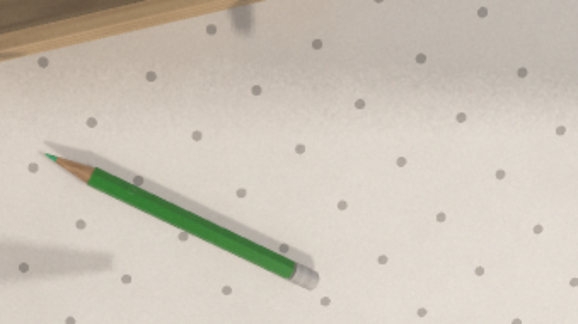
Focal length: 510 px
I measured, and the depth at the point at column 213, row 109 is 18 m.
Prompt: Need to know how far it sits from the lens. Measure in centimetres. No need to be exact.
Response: That 18 m doesn't fit this picture. I'd estimate 18 centimetres.

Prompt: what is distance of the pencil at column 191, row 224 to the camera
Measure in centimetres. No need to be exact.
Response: 18 centimetres from the camera.

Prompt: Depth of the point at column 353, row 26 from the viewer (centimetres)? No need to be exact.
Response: Close to 19 centimetres.

